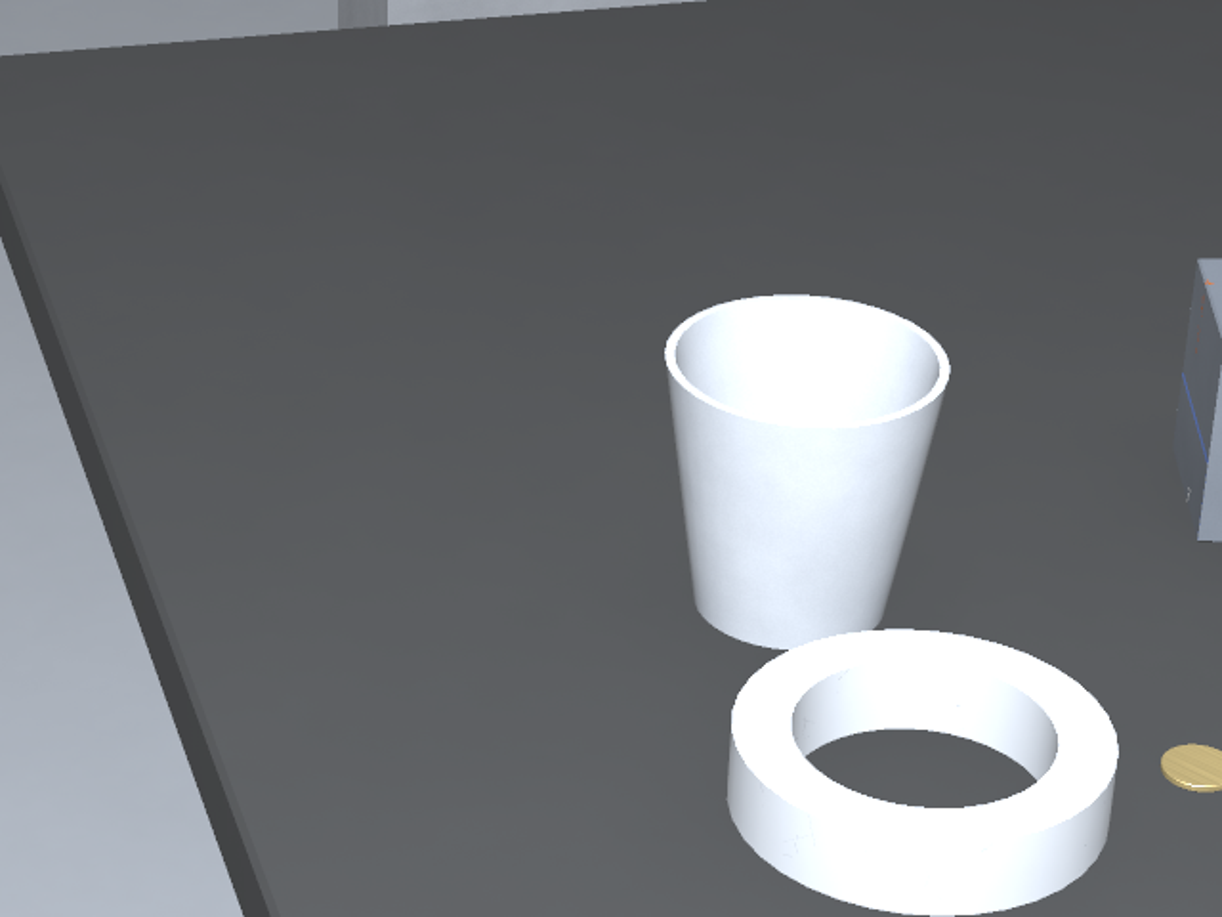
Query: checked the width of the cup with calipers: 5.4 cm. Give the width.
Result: 5.4 cm
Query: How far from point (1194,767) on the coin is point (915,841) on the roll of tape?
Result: ~8.5 cm
